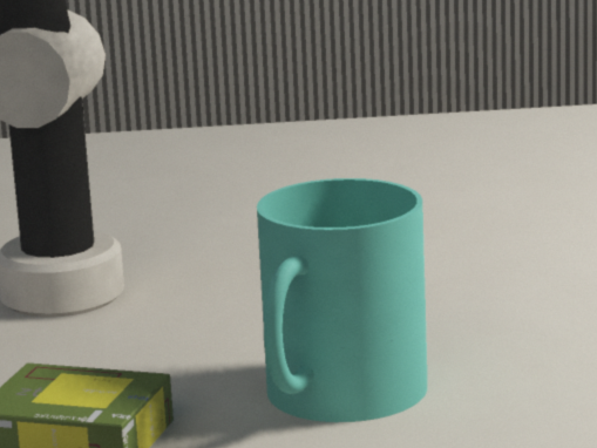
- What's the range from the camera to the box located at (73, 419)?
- 990 mm, roughly.
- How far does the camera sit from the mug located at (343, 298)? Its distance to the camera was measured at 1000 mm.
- The camera is 1000 mm from the mug located at (343, 298).
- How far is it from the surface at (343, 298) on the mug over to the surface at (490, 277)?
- 244 mm
